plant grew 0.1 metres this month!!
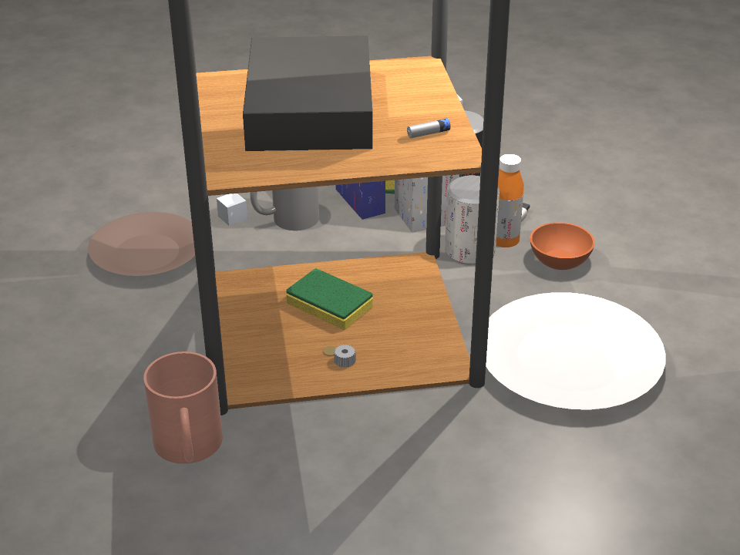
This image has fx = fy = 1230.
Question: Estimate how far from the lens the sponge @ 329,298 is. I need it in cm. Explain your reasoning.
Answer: Real span ≈ 10.5 cm
Edges: (296, 282), (363, 314)
Apparent span = √((363 - 296)² + (314 - 282)²) = 74 px
Distance from the camera = focal length × real span / apparent span = 1230 × 10.5 / 74 = 174.5 cm
